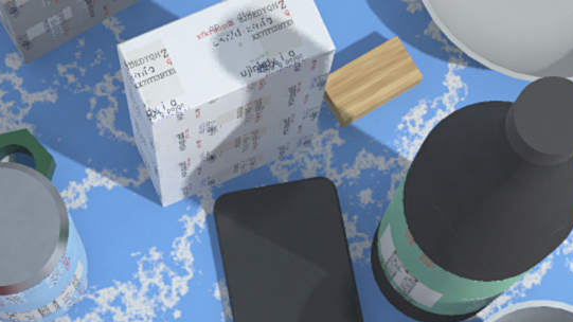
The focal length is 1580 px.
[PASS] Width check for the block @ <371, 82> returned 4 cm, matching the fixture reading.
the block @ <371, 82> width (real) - 4 cm.
